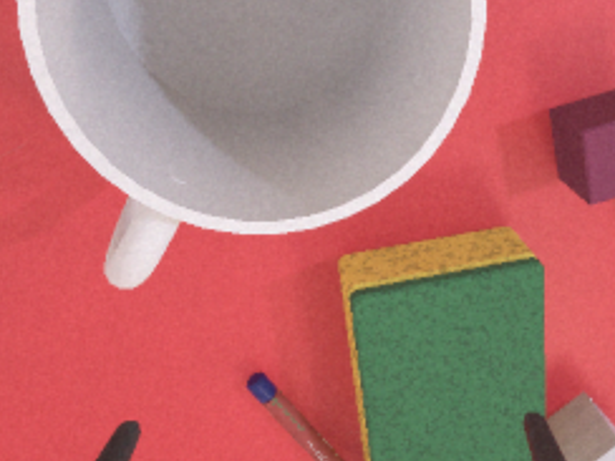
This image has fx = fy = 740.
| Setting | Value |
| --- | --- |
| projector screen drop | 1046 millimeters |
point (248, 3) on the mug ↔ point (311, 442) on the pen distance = 165 millimeters
